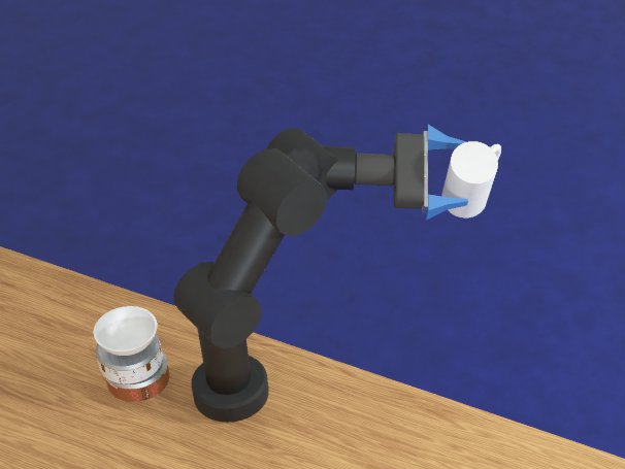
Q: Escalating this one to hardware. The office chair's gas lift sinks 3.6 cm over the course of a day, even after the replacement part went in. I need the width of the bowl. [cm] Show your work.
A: Depth ≈ 179.5 cm
Endpoints: (94, 330), (156, 330)
Size in the image = 156 - 94 = 62 px
Focal length ≈ 1350 px
Real size = depth · size in the image / focal length = 179.5 · 62 / 1350 = 8.2 cm
